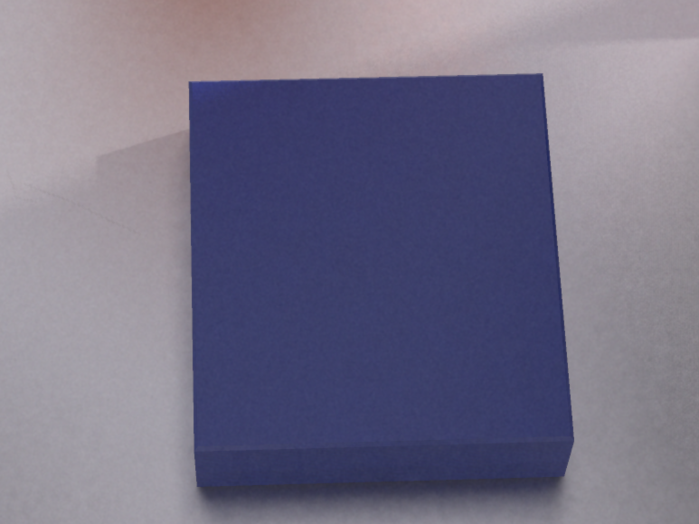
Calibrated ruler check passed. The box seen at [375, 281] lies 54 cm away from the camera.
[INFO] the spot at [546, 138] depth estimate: 55.7 cm
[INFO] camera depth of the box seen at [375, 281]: 54 cm
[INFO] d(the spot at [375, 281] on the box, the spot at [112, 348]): 6.2 cm
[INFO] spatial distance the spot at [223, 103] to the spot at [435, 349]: 7.5 cm
